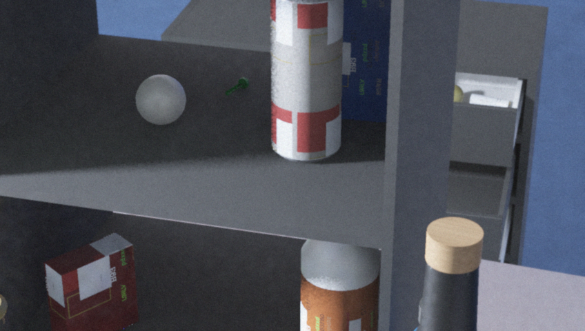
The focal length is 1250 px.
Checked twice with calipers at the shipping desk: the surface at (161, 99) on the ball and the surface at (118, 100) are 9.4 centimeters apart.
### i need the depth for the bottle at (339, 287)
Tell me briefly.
117.1 centimeters.

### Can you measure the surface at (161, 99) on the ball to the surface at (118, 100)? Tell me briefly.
Straight line: 9.4 centimeters.

